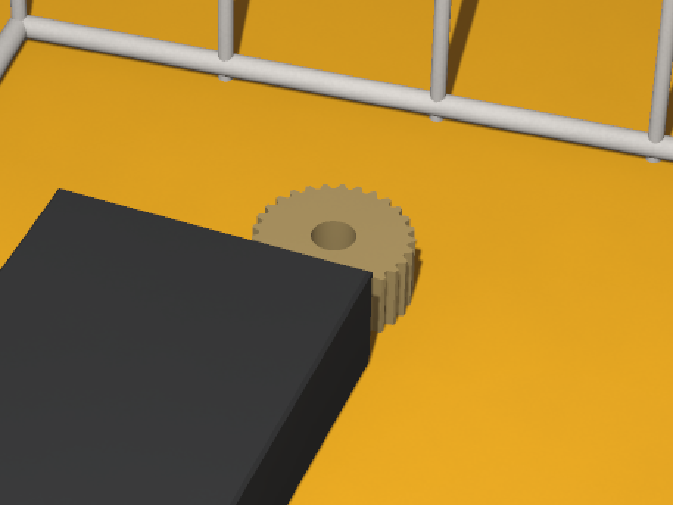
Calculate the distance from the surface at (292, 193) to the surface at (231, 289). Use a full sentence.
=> The direct distance between the surface at (292, 193) and the surface at (231, 289) works out to 4.8 centimeters.
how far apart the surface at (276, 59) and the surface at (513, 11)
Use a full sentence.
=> As the crow flies, the surface at (276, 59) to the surface at (513, 11) is 6 centimeters.
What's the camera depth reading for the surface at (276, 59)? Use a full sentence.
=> In camera coordinates, the surface at (276, 59) has a depth of 77.7 centimeters.
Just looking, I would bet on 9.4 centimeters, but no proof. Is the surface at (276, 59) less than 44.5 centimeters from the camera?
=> No.
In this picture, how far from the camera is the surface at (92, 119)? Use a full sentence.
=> The surface at (92, 119) is at a depth of 75.8 centimeters.
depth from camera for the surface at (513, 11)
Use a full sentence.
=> The surface at (513, 11) has a depth from the camera of 79.4 centimeters.
